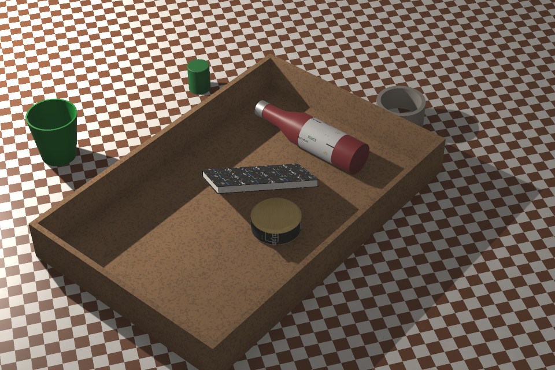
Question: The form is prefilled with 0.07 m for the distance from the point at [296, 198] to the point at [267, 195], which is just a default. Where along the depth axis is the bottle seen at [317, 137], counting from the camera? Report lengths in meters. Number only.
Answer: 1.89

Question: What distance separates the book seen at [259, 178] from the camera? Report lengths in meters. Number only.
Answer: 1.8

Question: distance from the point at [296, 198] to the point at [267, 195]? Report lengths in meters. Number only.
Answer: 0.05

